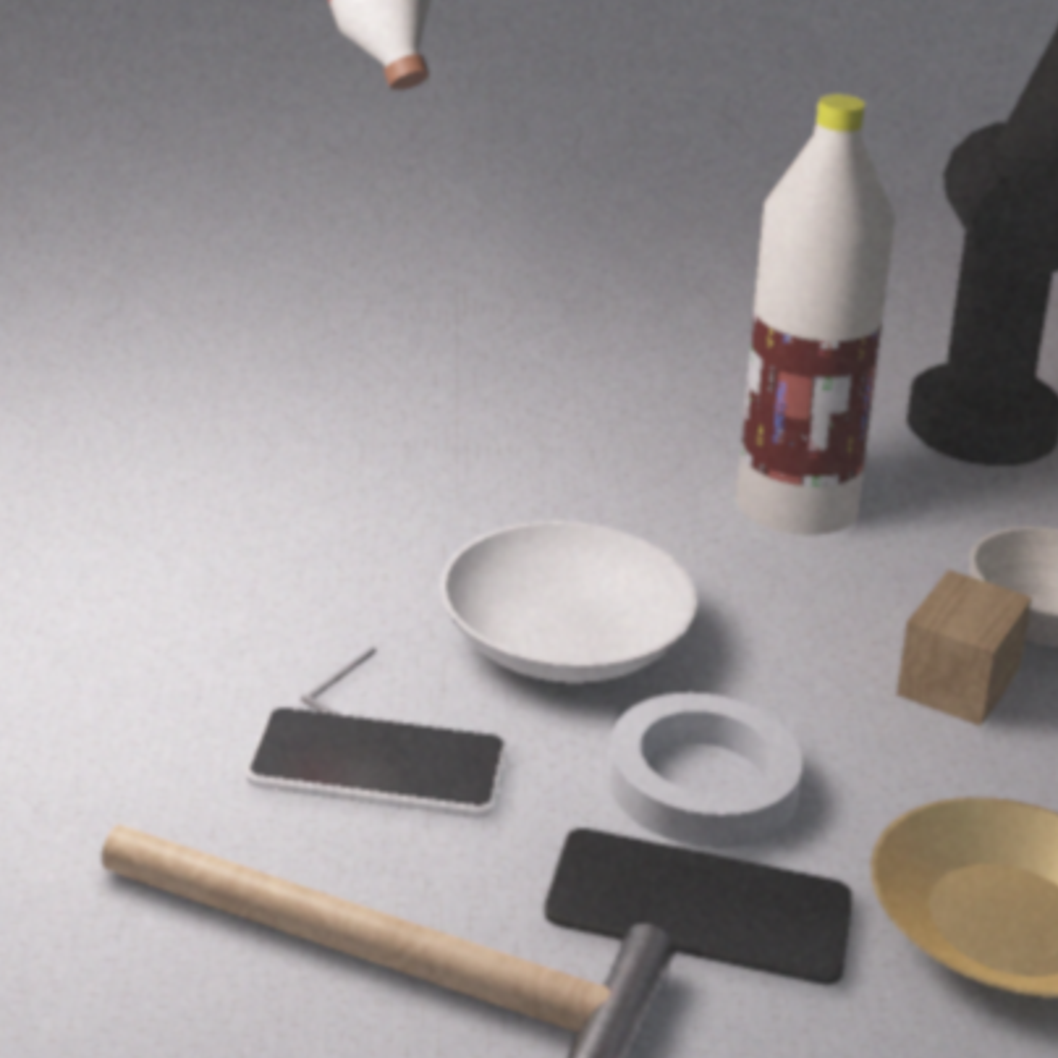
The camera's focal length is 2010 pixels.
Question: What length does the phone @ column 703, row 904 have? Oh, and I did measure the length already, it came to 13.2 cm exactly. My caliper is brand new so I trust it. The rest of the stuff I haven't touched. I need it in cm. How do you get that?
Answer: Physical size ≈ 13.2 cm (as stated)
There's nothing to calculate: the length is 13.2 cm.
